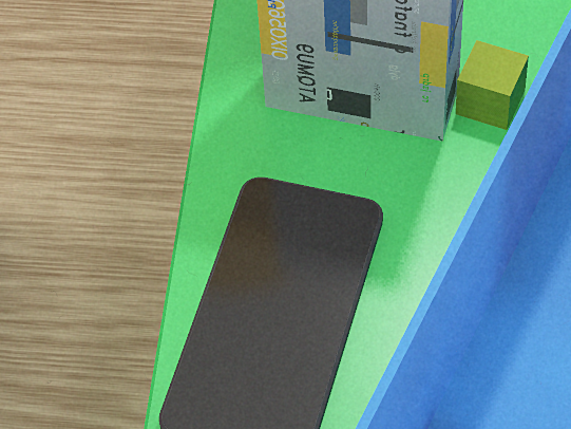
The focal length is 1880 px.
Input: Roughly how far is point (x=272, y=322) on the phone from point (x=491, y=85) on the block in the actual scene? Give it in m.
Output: 0.175
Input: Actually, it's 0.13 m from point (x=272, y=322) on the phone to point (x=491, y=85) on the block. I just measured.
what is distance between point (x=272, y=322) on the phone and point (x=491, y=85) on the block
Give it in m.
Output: 0.13
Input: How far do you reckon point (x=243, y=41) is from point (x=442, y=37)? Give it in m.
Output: 0.114
